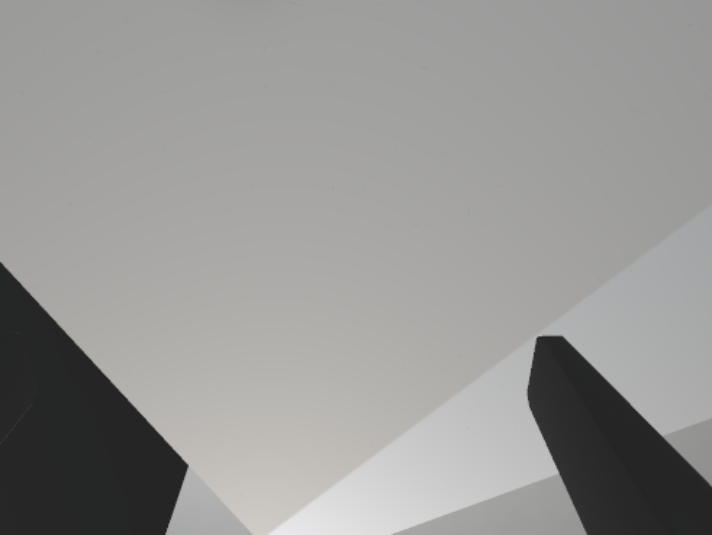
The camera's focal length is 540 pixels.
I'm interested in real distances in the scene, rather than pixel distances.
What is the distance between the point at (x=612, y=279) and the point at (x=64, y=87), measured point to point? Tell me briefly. About 433 millimetres apart.
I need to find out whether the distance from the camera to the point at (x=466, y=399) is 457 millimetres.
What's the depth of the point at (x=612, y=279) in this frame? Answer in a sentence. It's about 438 millimetres away.
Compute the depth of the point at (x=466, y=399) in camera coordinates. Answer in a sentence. It's 491 millimetres away.
